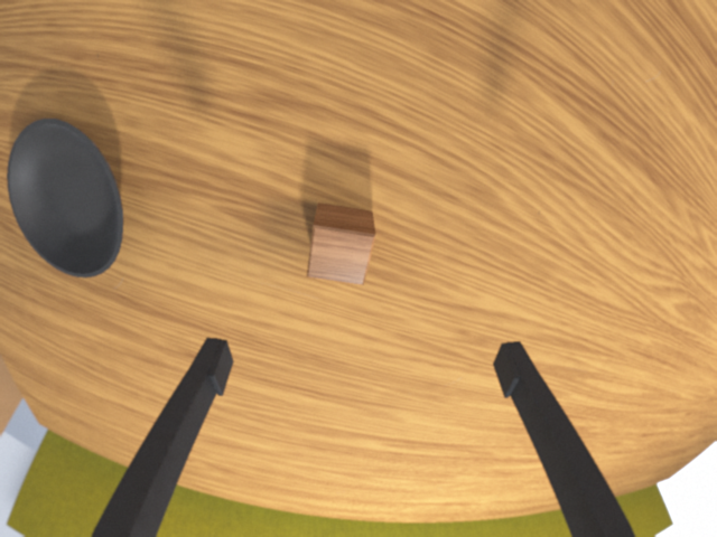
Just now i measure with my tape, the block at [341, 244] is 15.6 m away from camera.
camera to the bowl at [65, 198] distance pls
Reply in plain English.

Depth: 15.9 centimeters.

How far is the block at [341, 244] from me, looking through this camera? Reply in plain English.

It looks closer to 15.6 centimeters, so I'd double-check that 15.6 m.

